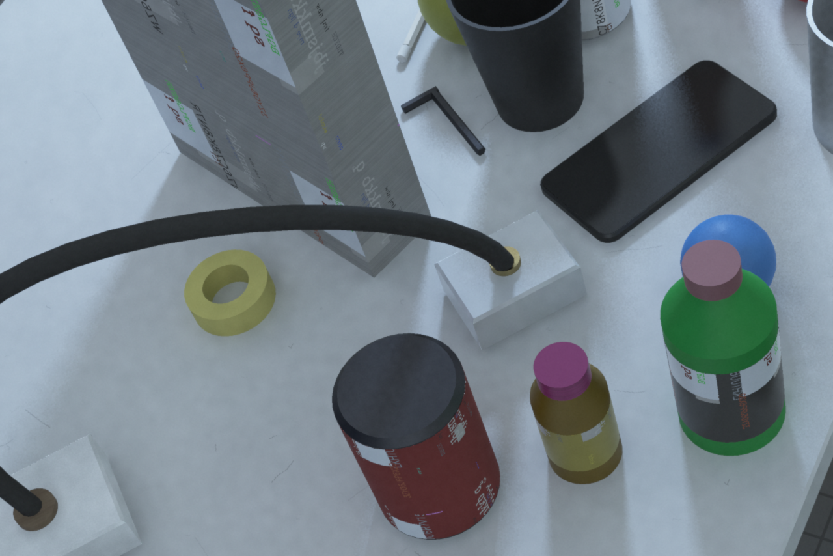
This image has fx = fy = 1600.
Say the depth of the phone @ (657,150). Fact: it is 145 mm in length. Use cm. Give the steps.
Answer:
Actual size: about 14.5 cm, as given
Edges: (569, 216), (745, 82)
Apparent size = sqrt((745 - 569)^2 + (216 - 82)^2) = 221 px
Distance = focal length * actual size / apparent size = 1600 * 14.5 / 221 = 105.0 cm
